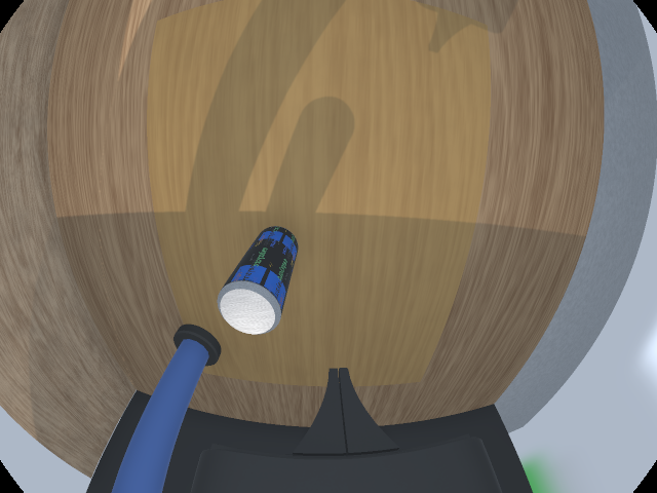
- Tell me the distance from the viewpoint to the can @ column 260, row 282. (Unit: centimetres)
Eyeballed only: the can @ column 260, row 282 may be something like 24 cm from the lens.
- Approximately 17.4 cm
